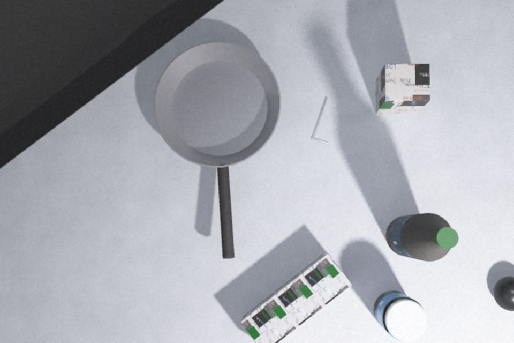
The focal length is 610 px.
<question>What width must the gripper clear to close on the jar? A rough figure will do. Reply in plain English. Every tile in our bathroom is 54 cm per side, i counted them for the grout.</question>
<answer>7 cm</answer>
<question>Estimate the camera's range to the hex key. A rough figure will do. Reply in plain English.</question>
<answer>It's about 116 cm away.</answer>
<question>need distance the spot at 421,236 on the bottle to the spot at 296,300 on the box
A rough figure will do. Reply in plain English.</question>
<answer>Somewhere around 27 cm.</answer>
